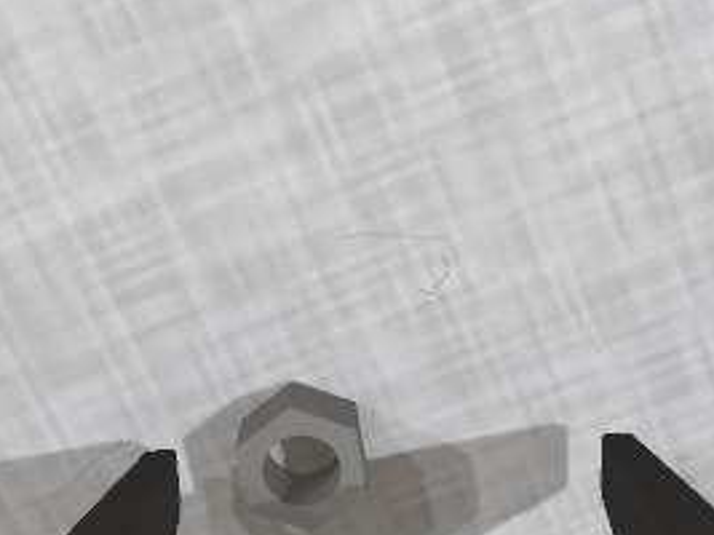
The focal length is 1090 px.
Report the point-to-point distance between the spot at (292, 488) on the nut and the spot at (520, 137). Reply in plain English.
Estimated: 0.057 metres.
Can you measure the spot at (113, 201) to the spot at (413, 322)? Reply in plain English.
I get 0.043 metres.
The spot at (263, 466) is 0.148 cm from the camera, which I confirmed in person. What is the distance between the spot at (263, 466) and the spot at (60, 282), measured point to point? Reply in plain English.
Estimated: 0.036 metres.
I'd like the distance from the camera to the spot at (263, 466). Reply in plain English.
Roughly 0.148 metres. The 0.148 cm figure must have the wrong number or unit.
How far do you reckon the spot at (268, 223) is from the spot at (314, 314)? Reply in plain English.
0.014 metres or so.
